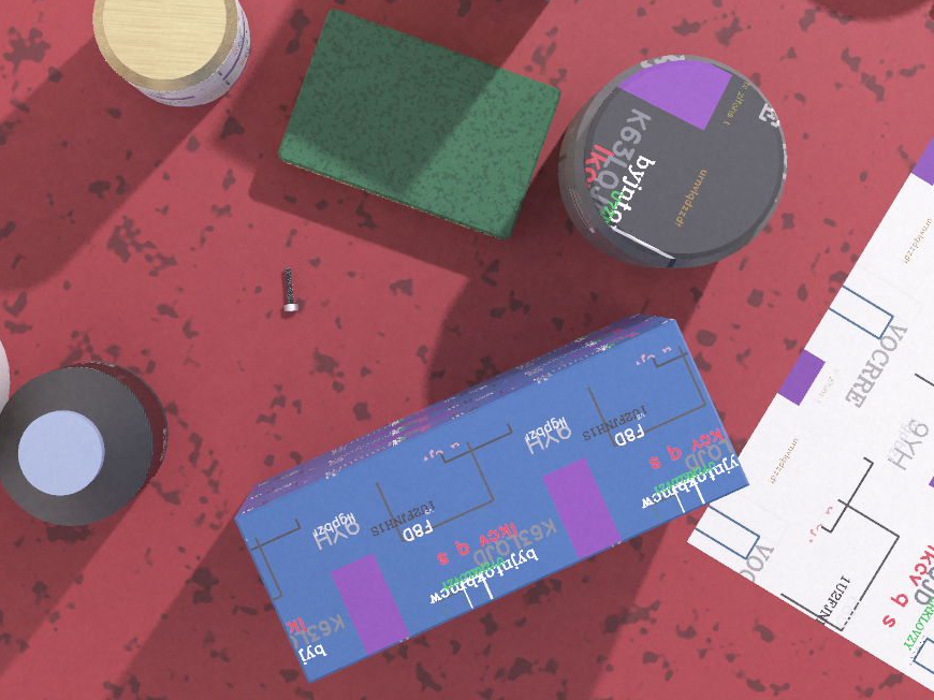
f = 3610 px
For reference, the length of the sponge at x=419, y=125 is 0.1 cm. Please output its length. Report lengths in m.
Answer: About 0.1m, going by the photo. Is 0.1 cm a typo?
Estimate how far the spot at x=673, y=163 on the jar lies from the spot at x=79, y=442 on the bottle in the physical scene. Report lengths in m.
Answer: 0.24m
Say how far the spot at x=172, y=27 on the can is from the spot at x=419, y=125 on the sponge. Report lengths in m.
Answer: 0.14m
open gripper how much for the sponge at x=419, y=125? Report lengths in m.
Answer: 0.06m
